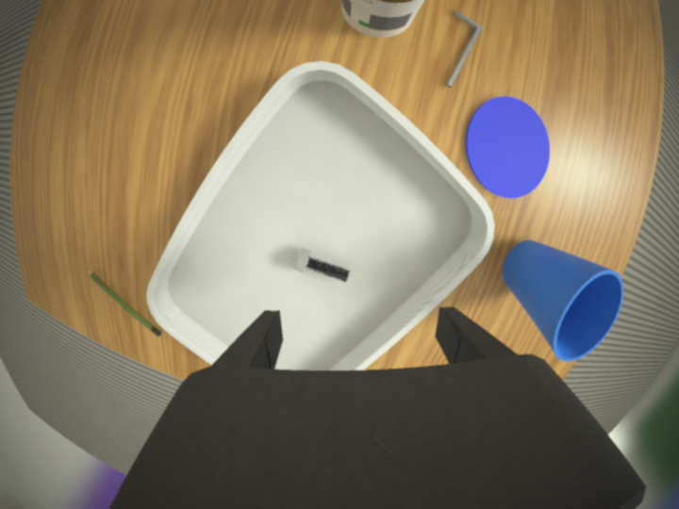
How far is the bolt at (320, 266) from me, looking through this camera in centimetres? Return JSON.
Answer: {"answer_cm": 23.7}
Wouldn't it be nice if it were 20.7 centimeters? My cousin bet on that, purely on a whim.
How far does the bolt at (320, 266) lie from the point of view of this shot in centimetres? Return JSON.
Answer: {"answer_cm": 23.7}
